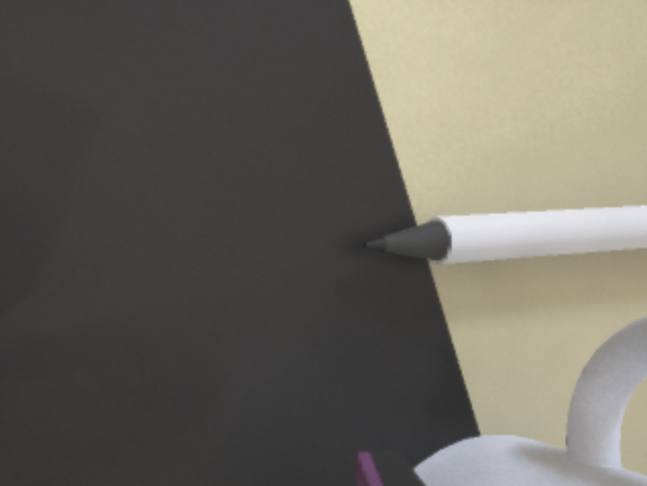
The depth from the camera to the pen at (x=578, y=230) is 175 mm.
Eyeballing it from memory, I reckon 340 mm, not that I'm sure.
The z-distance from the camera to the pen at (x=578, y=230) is 175 mm.
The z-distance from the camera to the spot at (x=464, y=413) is 172 mm.
